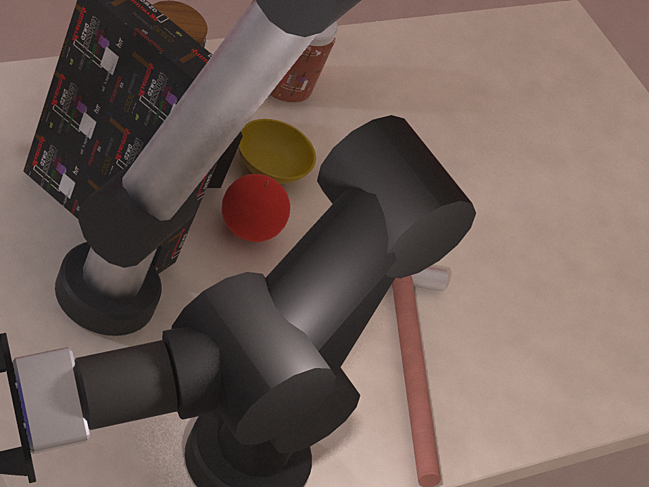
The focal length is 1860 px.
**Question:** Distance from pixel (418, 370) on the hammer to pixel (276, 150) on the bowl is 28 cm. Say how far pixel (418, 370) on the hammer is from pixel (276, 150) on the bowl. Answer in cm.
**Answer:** 28

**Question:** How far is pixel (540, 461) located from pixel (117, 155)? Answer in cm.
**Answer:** 45

